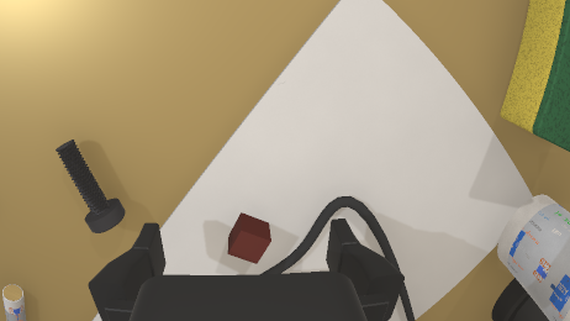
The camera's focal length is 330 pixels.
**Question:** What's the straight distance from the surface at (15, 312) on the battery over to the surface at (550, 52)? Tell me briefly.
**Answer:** Approximately 40.3 cm.

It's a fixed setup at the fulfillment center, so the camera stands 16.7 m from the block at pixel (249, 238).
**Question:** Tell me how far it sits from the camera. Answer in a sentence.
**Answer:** It looks closer to 16.7 cm, so I'd double-check that 16.7 m.

